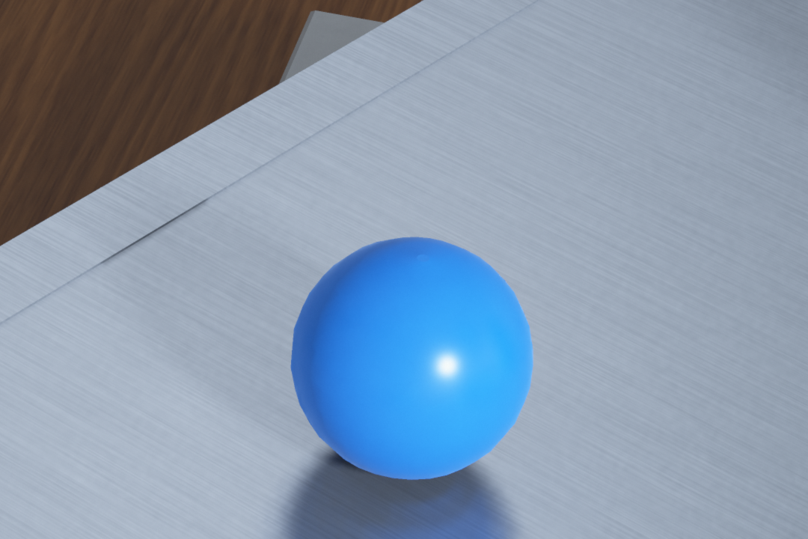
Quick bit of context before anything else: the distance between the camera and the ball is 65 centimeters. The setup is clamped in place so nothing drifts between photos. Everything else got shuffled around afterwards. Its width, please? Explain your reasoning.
Distance ≈ 65.0 cm (given)
Endpoints: (321, 277), (501, 437)
Size in the image = √((501 - 321)² + (437 - 277)²) = 241 px
Focal length ≈ 3700 px
Physical size = distance × size in the image / focal length = 65.0 × 241 / 3700 = 4.2 cm
